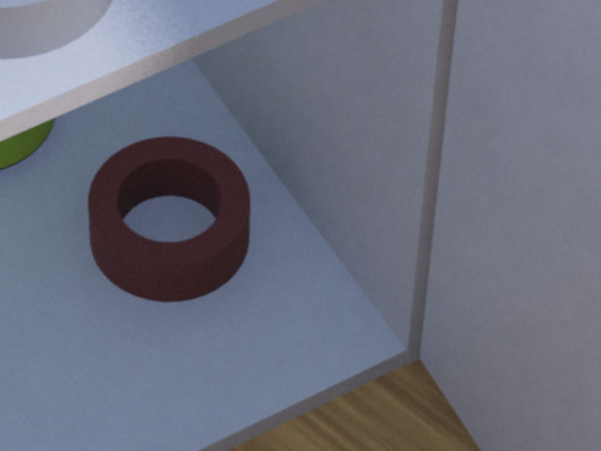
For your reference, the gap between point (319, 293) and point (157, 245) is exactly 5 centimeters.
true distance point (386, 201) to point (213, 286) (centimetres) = 7
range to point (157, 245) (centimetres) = 84
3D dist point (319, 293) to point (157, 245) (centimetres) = 5
